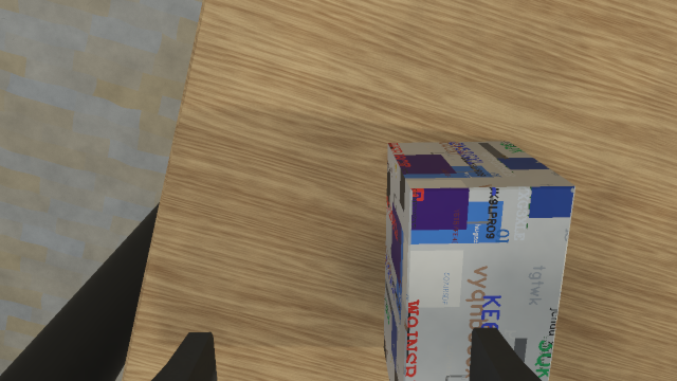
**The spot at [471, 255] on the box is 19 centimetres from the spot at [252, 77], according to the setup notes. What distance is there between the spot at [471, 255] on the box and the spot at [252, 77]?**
You said it's 19 centimetres.

